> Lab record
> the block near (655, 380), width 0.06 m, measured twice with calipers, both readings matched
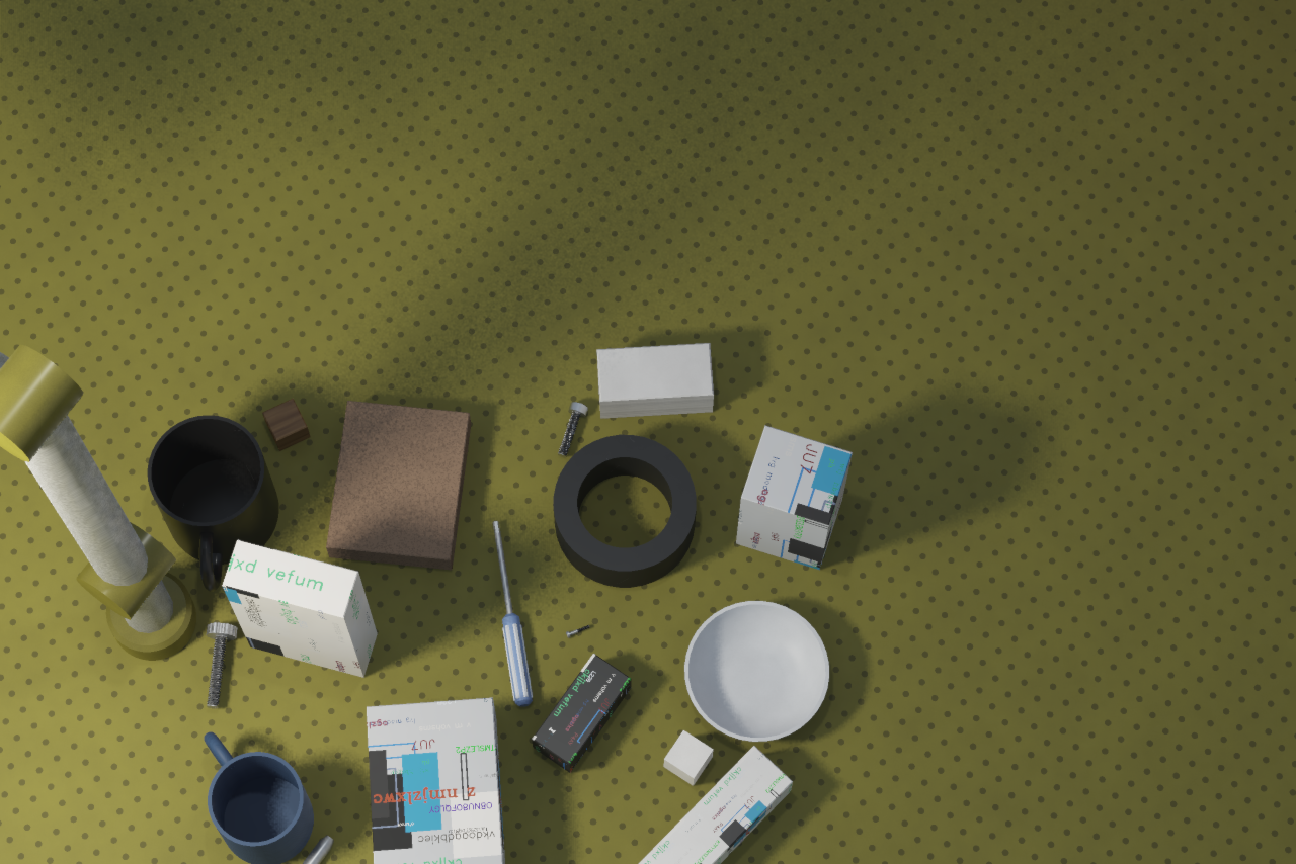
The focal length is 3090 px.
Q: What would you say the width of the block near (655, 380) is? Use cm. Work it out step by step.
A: Actual span = 6.0 cm (given)
There's nothing to calculate: the width is 6.0 cm.
